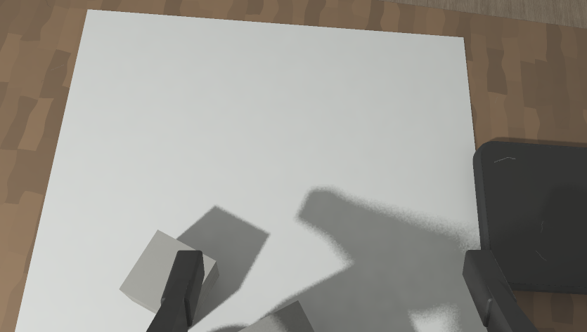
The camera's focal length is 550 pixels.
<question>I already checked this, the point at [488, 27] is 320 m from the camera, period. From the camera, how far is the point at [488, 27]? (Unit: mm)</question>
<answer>It looks closer to 319 mm, so I'd double-check that 320 m.</answer>
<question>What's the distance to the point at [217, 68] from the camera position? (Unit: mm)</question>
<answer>~293 mm</answer>
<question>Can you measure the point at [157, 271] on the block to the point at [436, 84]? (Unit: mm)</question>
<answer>~176 mm</answer>
